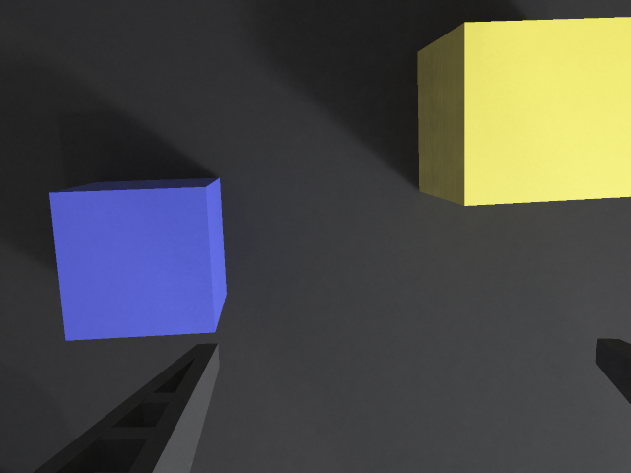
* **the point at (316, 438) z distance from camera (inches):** 9.2
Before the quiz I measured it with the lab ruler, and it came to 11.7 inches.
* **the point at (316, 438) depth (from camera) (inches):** 11.7
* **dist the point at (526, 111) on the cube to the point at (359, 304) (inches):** 5
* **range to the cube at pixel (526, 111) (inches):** 8.2
